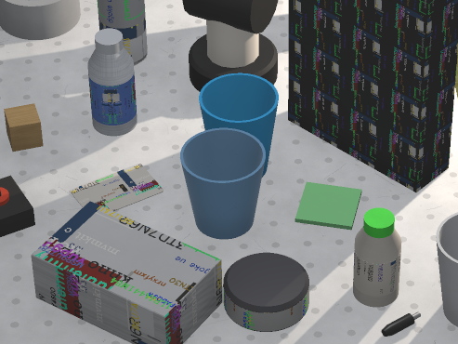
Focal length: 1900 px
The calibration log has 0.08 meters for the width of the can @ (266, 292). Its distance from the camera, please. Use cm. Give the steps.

Physical size ≈ 8.0 cm, as given
Endpoints: (223, 292), (308, 292)
Size in the image = 308 − 223 = 85 px
Distance = focal length × physical size / size in the image = 1900 × 8.0 / 85 = 178.8 cm
